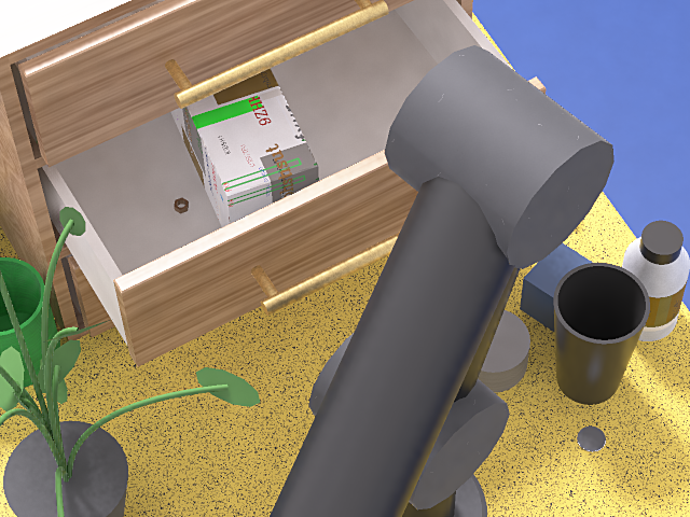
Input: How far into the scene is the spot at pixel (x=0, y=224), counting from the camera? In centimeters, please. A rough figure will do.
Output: Estimated at 148 centimeters.
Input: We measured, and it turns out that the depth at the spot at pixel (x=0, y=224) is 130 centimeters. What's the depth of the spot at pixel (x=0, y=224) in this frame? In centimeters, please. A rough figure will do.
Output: Depth: 130 centimeters.
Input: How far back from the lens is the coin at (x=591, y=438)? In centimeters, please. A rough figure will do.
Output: The depth is 120 centimeters.
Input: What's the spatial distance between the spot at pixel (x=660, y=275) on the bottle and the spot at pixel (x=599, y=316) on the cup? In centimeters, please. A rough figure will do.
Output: It comes to 5 centimeters.
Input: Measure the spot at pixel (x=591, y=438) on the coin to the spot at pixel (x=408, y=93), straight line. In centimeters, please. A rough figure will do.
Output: Straight line: 25 centimeters.
